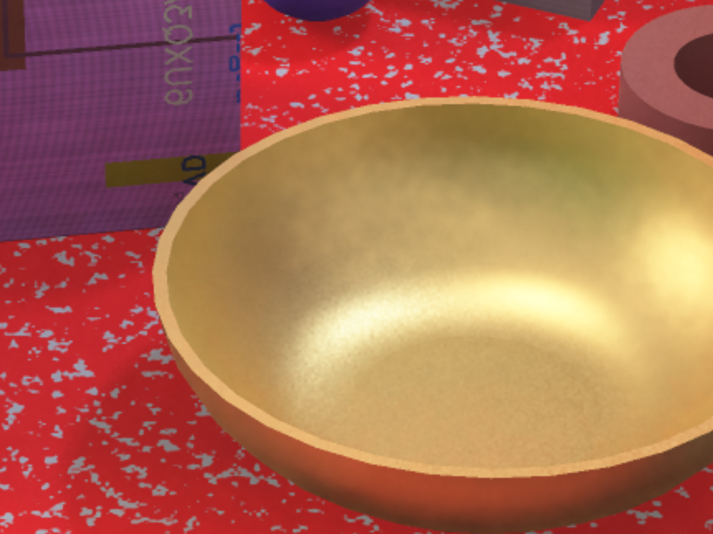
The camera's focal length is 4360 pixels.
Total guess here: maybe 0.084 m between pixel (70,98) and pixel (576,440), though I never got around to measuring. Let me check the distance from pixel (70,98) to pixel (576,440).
0.144 m
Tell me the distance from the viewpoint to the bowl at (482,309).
0.989 m
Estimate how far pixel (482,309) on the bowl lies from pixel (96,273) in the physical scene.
0.09 m
